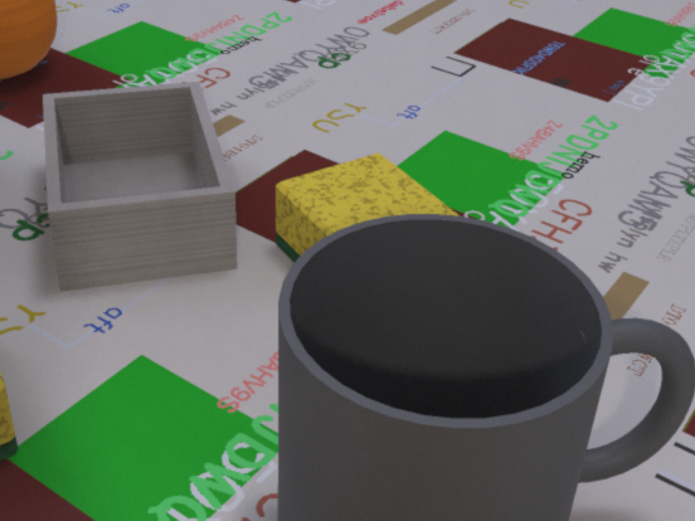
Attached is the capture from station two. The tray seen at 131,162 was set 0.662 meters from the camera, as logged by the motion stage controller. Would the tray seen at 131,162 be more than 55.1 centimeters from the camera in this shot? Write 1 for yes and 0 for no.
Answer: 1
